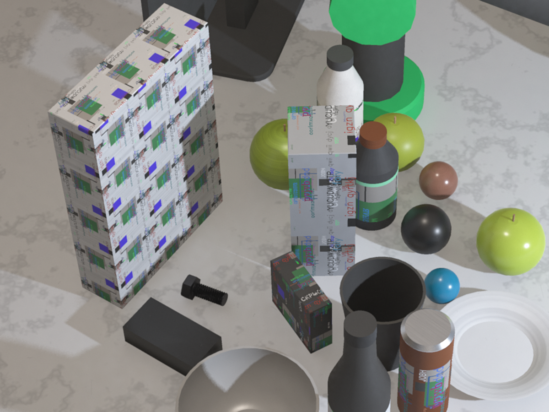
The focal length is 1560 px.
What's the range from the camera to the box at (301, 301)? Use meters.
1.63
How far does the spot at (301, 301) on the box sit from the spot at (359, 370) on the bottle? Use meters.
0.21
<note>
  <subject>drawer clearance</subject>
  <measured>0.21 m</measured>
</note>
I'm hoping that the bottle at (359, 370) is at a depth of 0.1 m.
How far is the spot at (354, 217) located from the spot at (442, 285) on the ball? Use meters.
0.12
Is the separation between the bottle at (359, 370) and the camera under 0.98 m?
No
